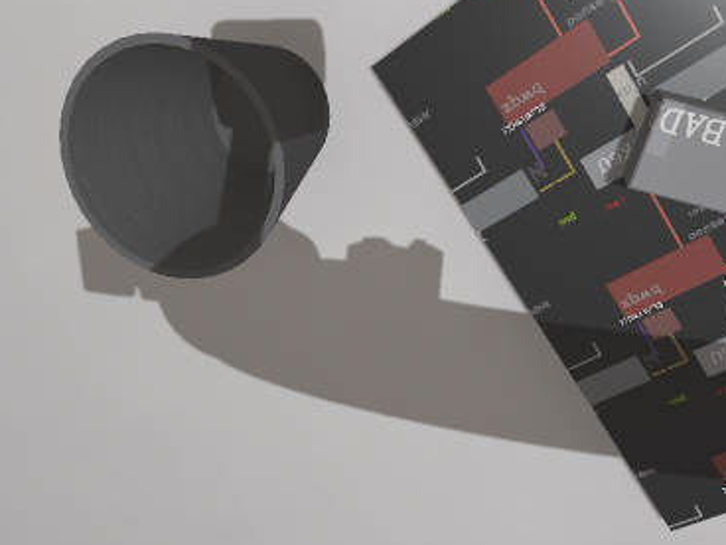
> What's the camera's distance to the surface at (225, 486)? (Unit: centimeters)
41 centimeters
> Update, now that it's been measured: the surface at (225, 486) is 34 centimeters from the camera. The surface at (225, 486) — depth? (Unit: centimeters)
34 centimeters
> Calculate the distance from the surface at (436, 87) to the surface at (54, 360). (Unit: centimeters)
21 centimeters
